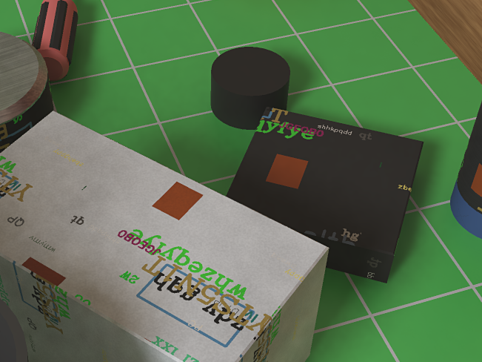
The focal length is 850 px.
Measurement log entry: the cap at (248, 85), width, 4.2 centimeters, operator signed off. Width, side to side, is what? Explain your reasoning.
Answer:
Actual span = 4.2 cm (given)
So the width is 4.2 cm.
